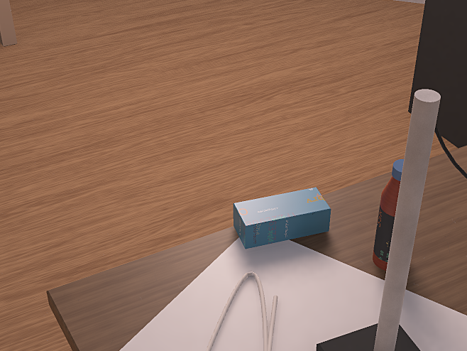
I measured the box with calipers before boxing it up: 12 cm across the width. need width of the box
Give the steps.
Physical span = 12.0 cm (from the question)
There's nothing to calculate: the width is 12.0 cm.
